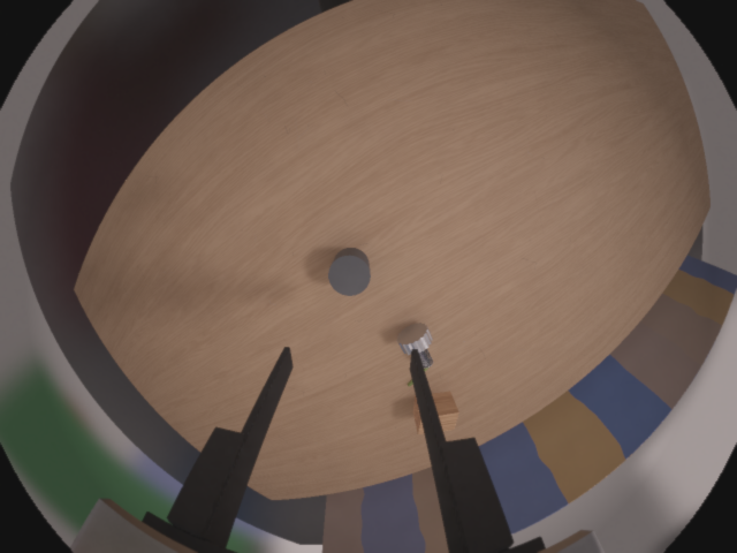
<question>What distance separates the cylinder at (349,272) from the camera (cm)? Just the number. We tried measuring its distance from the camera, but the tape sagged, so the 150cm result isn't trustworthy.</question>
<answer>23.2</answer>
